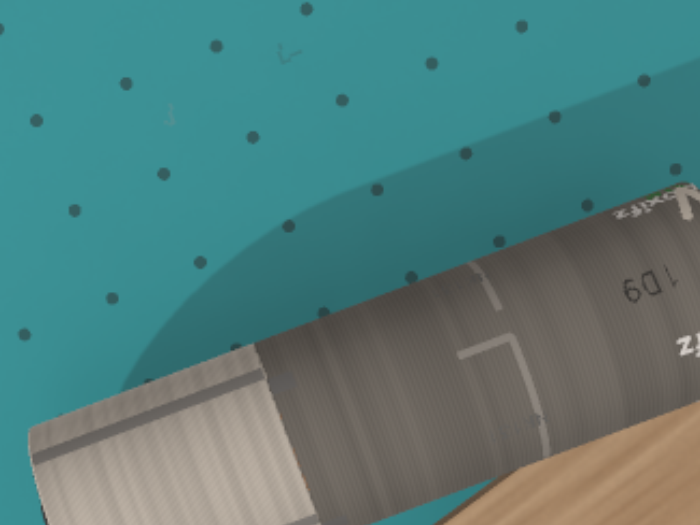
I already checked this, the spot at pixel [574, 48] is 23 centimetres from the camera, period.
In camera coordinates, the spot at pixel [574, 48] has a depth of 23 centimetres.
